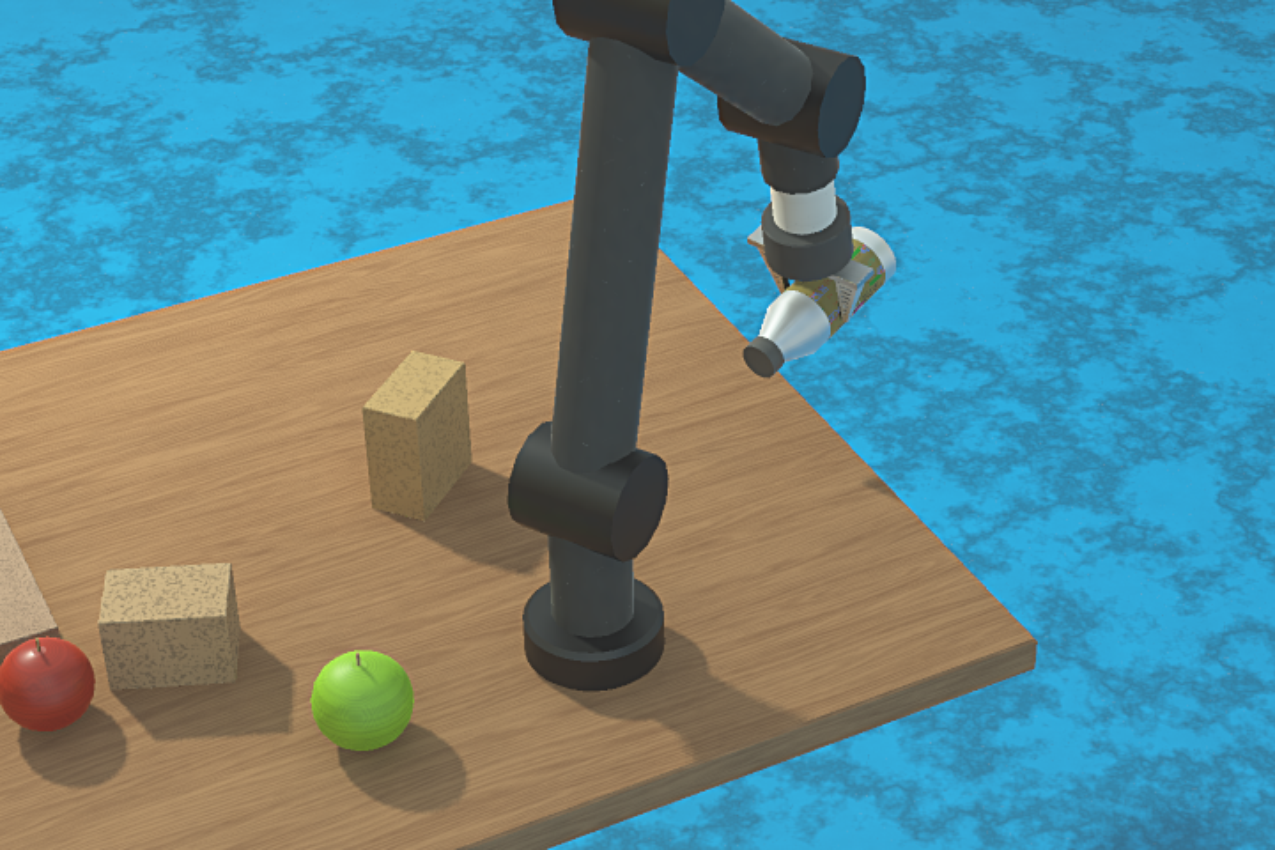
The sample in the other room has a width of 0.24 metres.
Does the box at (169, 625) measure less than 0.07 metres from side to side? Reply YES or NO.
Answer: NO
